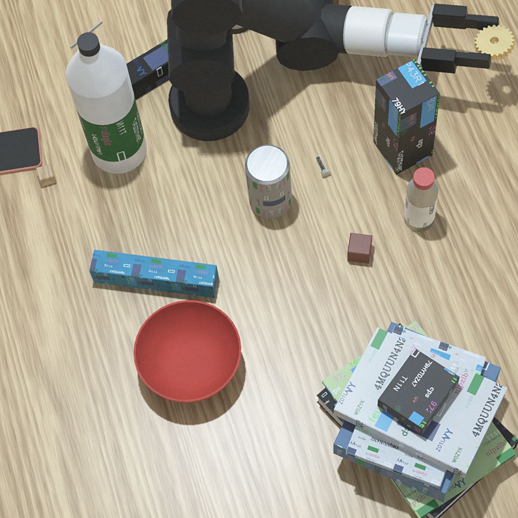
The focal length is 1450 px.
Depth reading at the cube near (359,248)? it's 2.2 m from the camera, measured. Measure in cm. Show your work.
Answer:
Depth = 220.0 cm, as given
There's nothing to calculate: the depth is 220.0 cm.
